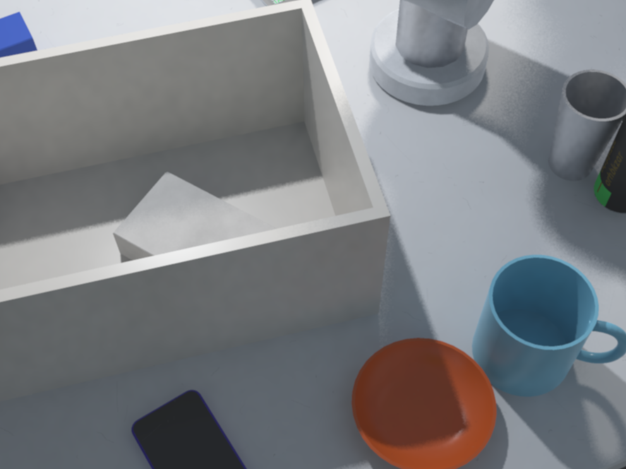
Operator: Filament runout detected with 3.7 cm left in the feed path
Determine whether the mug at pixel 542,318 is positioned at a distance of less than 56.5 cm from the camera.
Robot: No.
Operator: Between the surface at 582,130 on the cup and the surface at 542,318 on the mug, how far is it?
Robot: About 18.5 cm.
